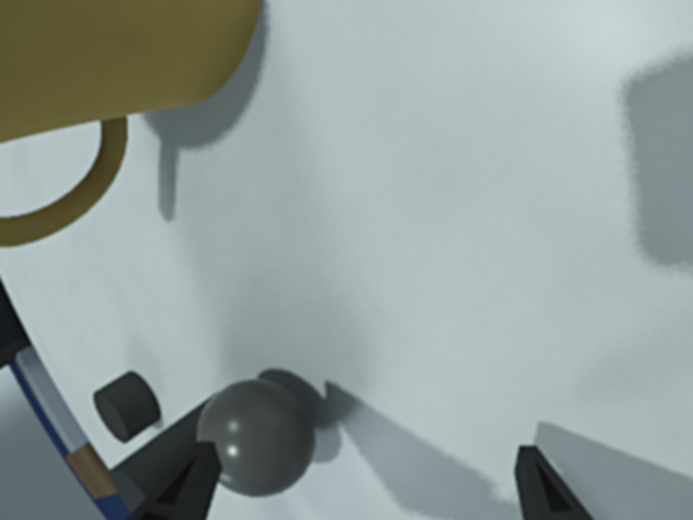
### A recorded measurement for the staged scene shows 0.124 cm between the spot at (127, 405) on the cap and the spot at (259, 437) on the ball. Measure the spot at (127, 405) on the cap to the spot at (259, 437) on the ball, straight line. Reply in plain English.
0.124 cm can't be right. It looks like about 0.124 metres.

